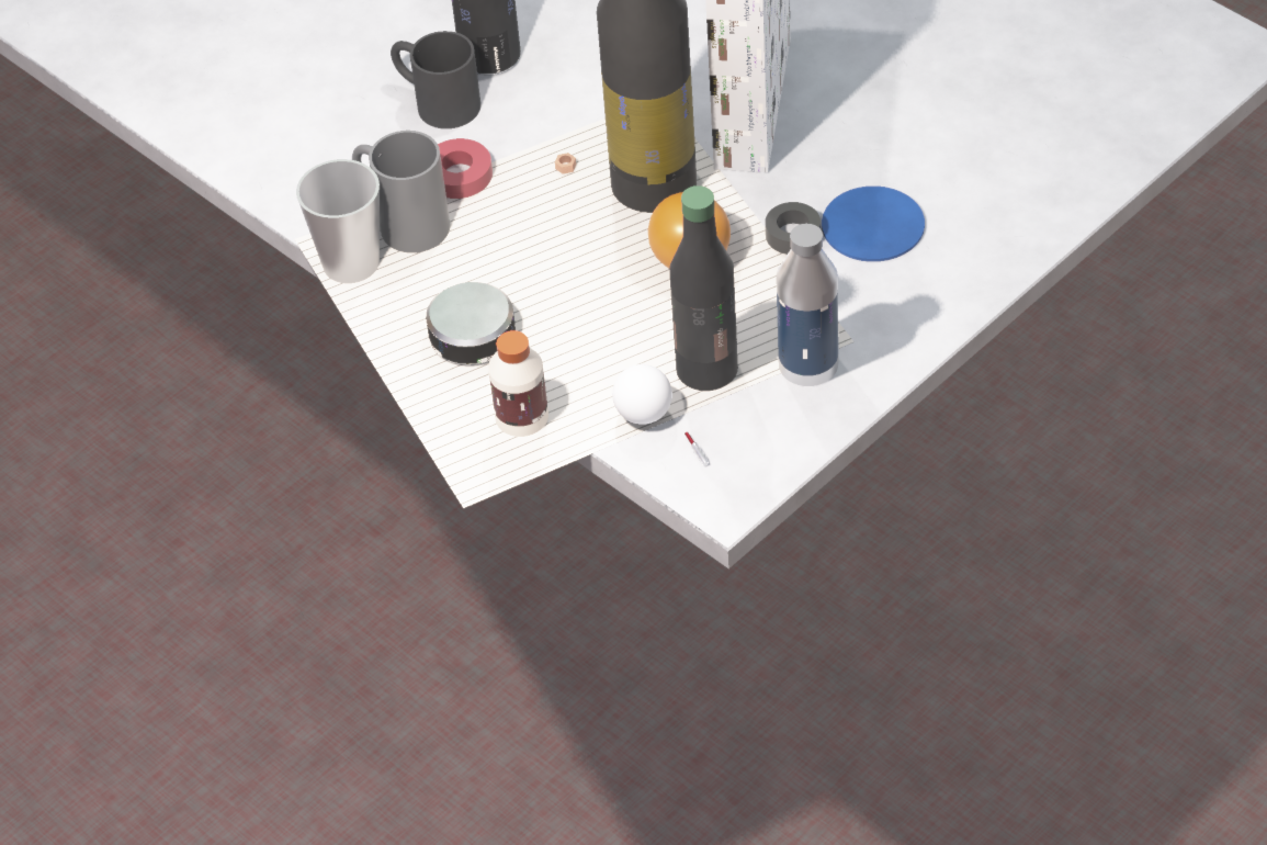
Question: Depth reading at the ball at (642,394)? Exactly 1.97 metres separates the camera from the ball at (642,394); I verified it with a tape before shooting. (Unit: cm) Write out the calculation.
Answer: Depth ≈ 197.0 cm, as given
There's nothing to calculate: the depth is 197.0 cm.
